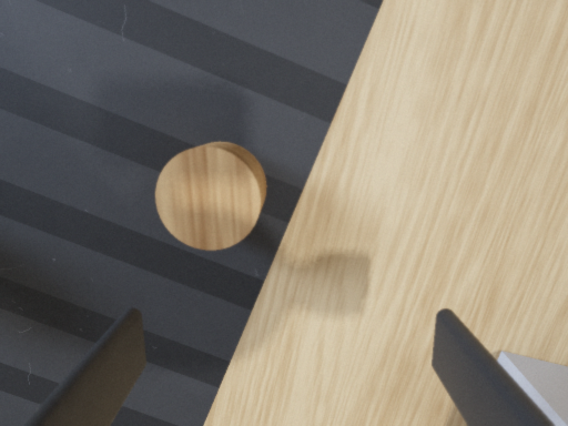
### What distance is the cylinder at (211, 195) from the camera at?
13.1 cm.

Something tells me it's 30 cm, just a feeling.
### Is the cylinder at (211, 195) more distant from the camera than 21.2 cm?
No.

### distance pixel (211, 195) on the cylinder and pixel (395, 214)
7.7 cm.

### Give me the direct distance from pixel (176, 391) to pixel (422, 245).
13.3 cm.

